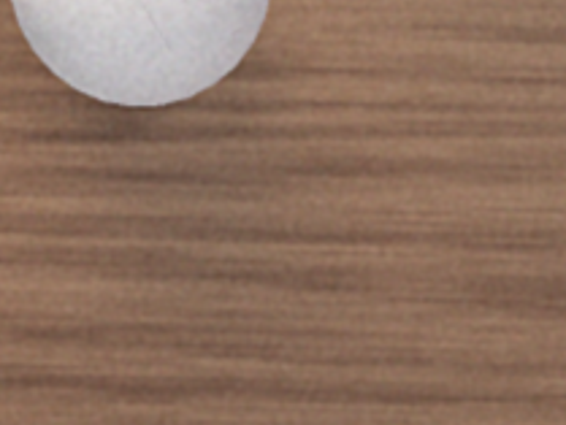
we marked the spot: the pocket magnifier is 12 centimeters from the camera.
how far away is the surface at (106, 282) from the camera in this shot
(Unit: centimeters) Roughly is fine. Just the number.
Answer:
29
